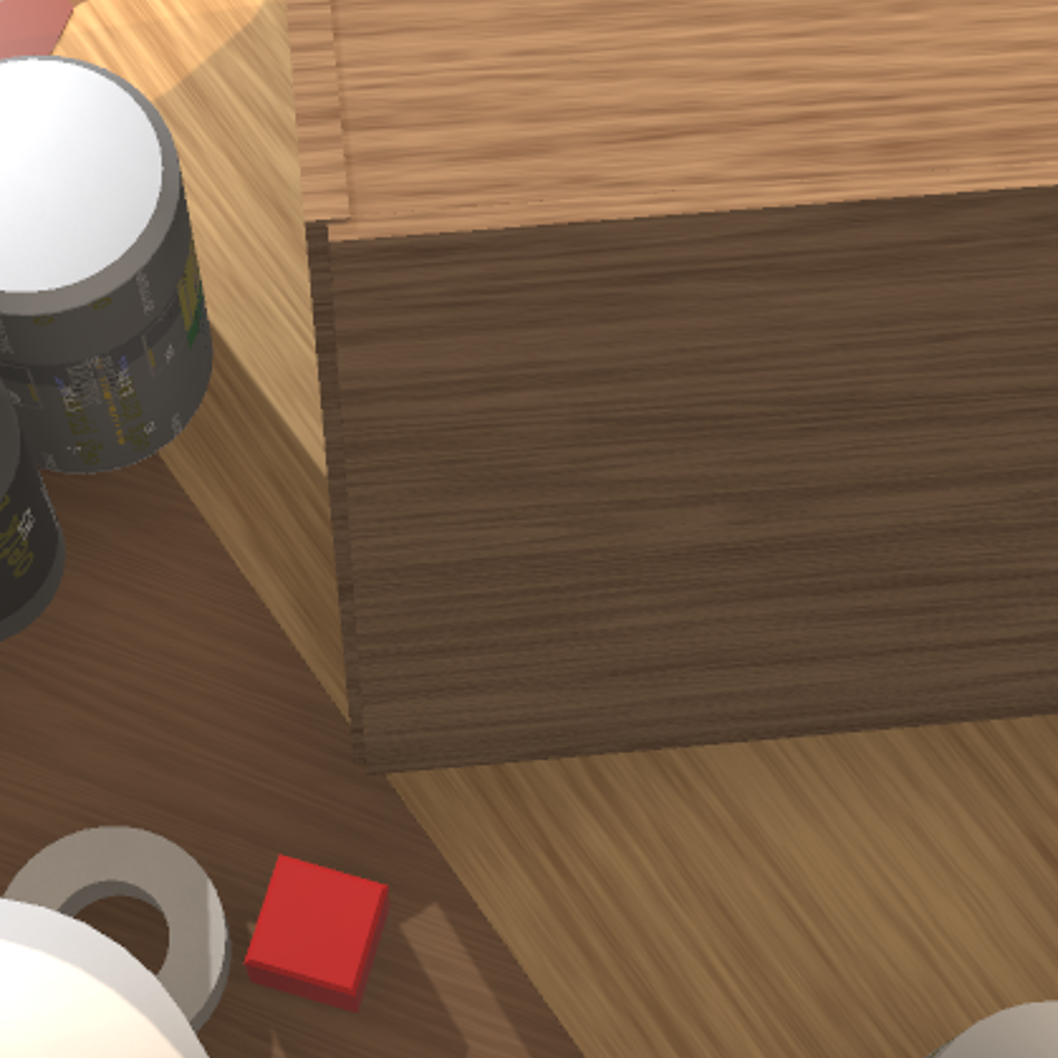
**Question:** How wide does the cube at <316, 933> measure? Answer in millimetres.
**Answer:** 31

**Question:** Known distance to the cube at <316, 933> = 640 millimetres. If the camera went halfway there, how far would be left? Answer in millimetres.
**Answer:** 320

